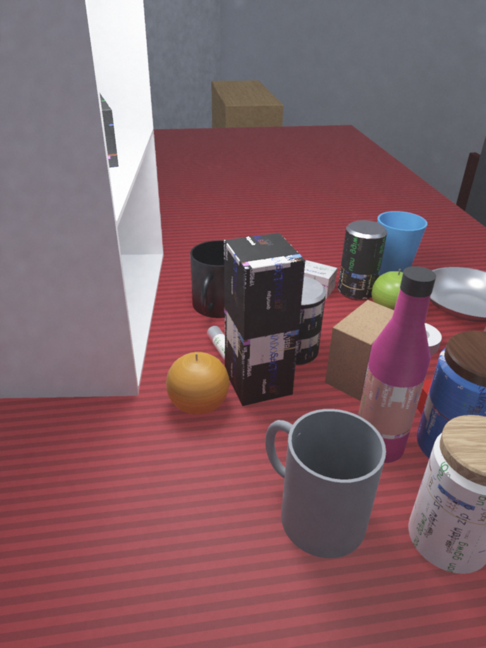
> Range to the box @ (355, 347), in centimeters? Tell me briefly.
64 centimetres or so.
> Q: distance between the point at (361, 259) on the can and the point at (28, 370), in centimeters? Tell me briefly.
Close to 52.6 centimetres.
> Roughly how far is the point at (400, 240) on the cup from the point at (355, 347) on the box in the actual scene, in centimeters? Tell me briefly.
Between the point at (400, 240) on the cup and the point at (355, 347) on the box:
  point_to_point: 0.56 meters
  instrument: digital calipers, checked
According to the information above, 56 centimetres.
